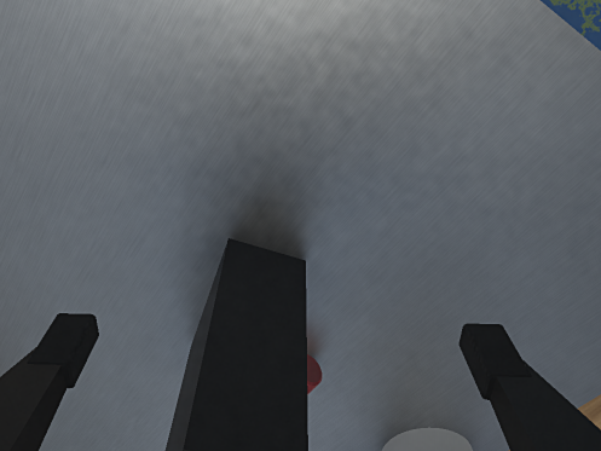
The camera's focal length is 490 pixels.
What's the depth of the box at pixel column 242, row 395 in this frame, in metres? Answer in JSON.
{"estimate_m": 0.151}
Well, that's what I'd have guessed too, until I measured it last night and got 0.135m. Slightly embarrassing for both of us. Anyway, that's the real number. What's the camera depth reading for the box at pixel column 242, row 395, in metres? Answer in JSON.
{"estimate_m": 0.135}
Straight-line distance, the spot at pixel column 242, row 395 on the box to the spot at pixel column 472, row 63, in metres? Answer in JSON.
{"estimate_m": 0.118}
